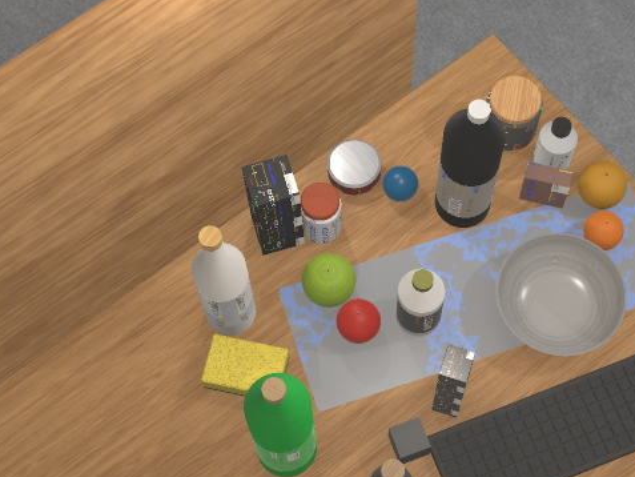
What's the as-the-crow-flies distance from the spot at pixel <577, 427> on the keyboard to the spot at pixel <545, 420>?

approximately 0.05 metres

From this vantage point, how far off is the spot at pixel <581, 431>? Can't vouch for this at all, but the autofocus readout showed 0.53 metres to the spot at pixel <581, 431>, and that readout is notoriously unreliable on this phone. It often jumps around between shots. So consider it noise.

approximately 1.86 metres

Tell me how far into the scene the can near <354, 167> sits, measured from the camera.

approximately 2.01 metres

